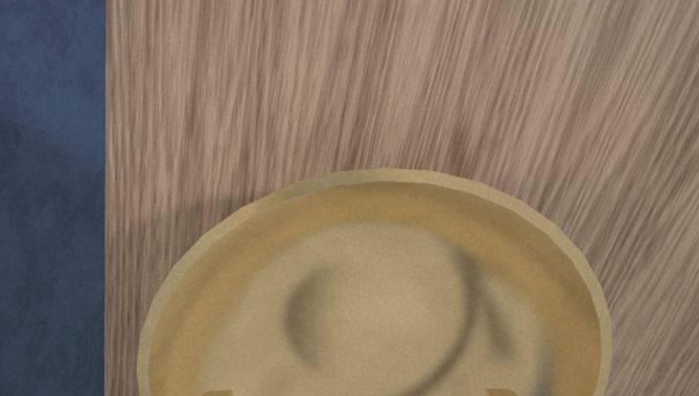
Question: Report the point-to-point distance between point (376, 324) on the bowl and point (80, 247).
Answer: Around 678 millimetres.

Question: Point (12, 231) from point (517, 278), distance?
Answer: Around 564 millimetres.

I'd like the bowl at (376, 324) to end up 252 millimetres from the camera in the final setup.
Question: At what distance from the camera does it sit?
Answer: Estimated at 156 millimetres.

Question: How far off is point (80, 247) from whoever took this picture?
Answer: About 680 millimetres.

